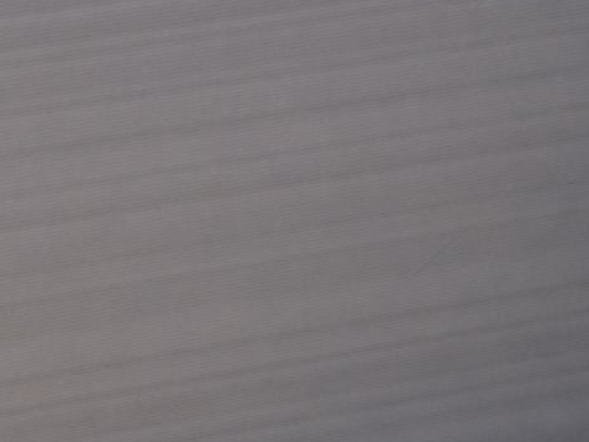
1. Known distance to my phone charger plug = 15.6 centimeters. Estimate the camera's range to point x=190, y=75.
42.4 centimeters
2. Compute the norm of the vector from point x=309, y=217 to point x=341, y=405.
3.2 centimeters
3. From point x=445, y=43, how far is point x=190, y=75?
3.6 centimeters
